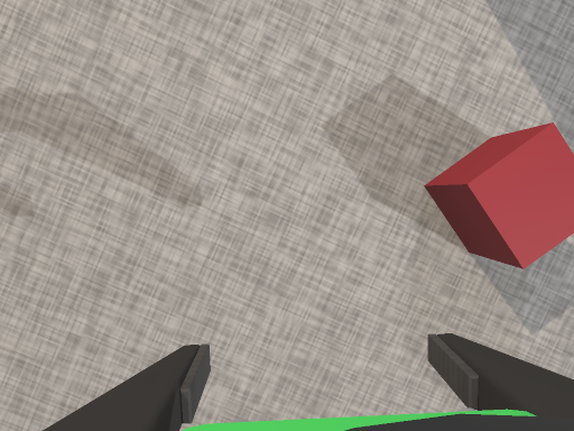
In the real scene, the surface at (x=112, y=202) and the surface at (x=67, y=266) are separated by 3.4cm, point to point.
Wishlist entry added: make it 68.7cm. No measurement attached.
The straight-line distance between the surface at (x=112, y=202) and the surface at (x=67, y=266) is 3.4cm.
